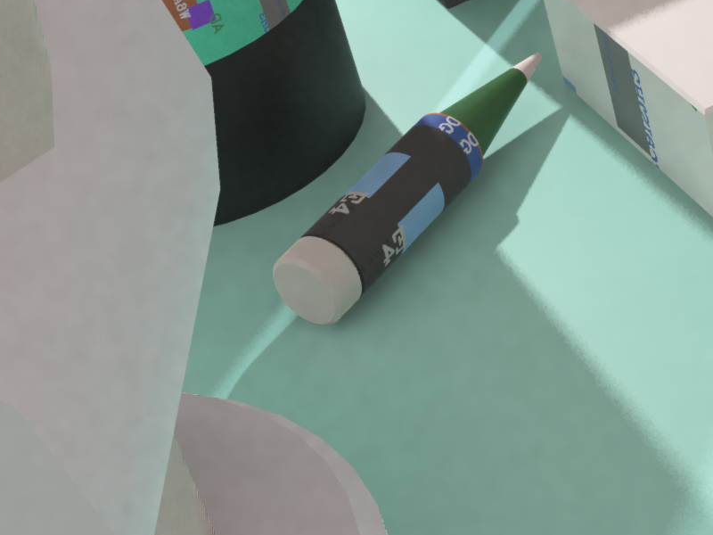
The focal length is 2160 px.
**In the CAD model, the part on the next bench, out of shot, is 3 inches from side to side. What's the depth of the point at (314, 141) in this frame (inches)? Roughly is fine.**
roughly 19 inches

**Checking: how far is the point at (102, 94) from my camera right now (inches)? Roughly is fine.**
roughly 12 inches

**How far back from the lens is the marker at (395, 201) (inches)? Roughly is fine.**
roughly 18 inches

